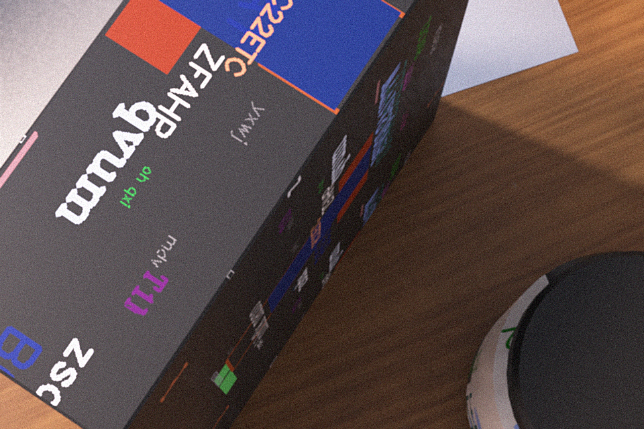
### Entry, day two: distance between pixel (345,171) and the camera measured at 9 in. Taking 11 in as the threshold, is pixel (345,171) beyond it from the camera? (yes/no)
No

